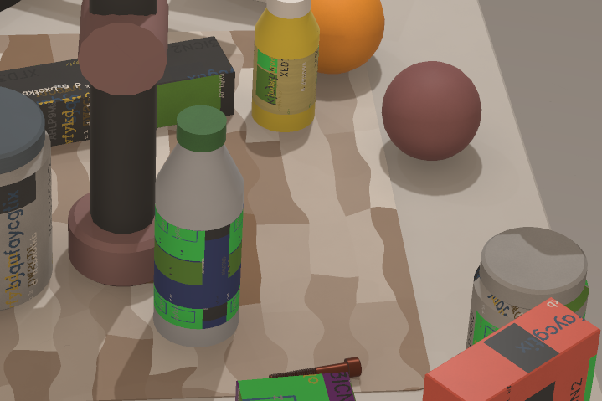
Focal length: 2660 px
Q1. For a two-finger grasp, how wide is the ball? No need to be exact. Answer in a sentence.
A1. It measures about 7 centimeters.

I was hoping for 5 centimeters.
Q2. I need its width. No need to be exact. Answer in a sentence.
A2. It measures about 7 centimeters.

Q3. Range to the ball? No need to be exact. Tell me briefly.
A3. Maybe 179 centimeters.

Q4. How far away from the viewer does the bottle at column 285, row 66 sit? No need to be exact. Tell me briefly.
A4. Somewhere near 181 centimeters.

